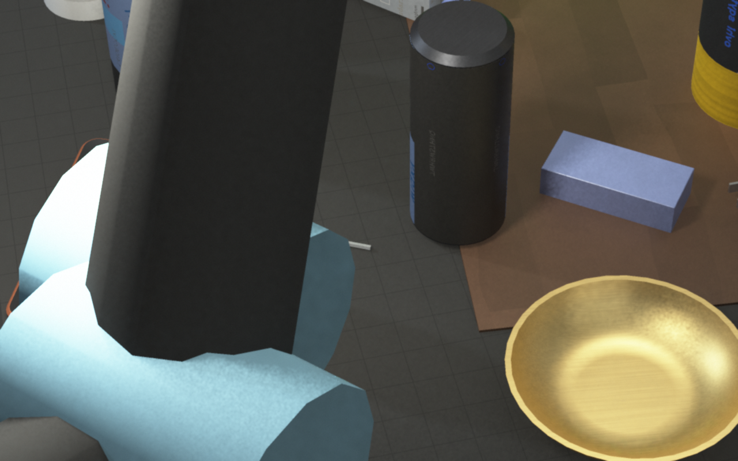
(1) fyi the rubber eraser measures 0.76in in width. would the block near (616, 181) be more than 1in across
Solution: yes
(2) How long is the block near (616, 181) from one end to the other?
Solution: 3.2in
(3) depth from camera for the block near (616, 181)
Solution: 38.9in
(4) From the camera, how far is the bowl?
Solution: 36in
